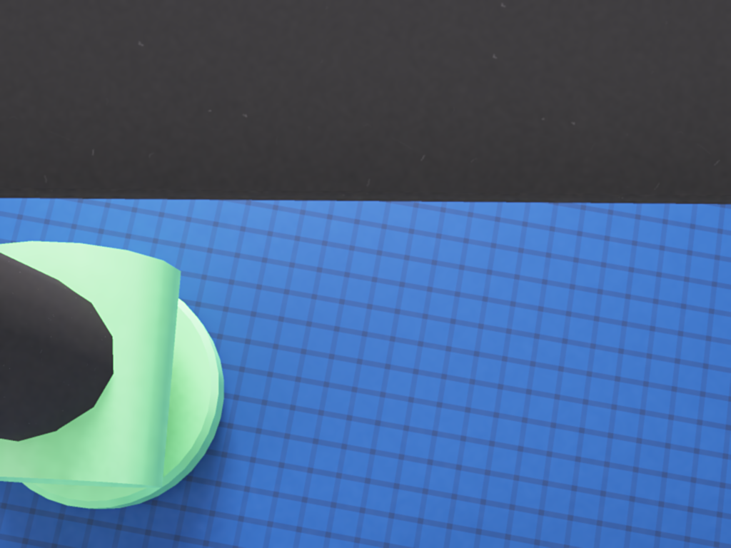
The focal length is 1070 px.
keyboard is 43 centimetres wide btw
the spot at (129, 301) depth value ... 55 centimetres.
